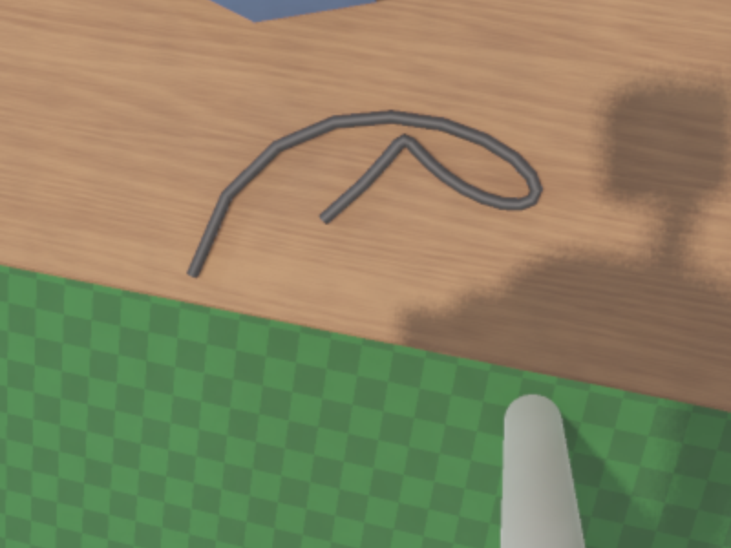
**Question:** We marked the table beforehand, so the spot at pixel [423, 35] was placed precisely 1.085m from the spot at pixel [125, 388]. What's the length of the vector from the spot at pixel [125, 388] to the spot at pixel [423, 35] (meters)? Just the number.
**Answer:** 1.085

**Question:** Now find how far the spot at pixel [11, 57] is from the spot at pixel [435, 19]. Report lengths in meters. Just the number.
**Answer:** 0.206

